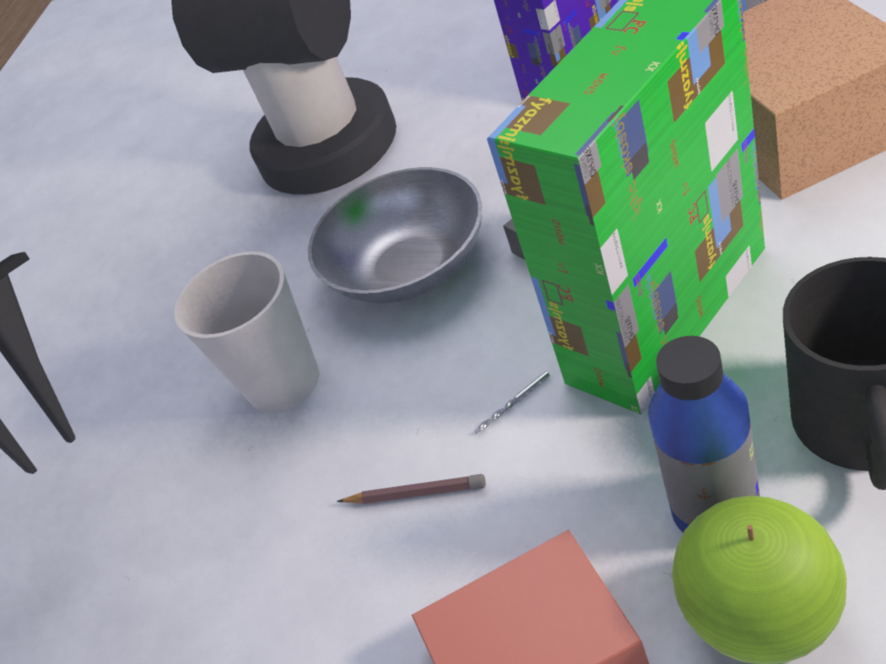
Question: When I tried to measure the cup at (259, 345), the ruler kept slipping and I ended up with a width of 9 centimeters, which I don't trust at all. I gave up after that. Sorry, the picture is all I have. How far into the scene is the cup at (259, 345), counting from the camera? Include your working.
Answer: Real size ≈ 7.0 cm
Opposite edges: (218, 367), (292, 297)
Apparent size = √((292 - 218)² + (367 - 297)²) = 102 px
Focal length ≈ 1020 px
Depth = focal length · real size / apparent size = 1020 · 7.0 / 102 = 70.0 cm
